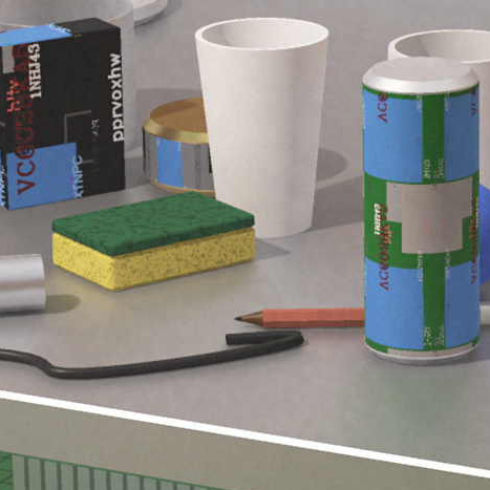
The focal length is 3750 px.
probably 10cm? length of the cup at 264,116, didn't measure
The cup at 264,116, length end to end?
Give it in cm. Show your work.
Distance ≈ 192.3 cm
Opposite edges: (261, 18), (261, 237)
Size in the image = 237 − 18 = 219 px
Actual size = distance × size in the image / focal length = 192.3 × 219 / 3750 = 11.2 cm
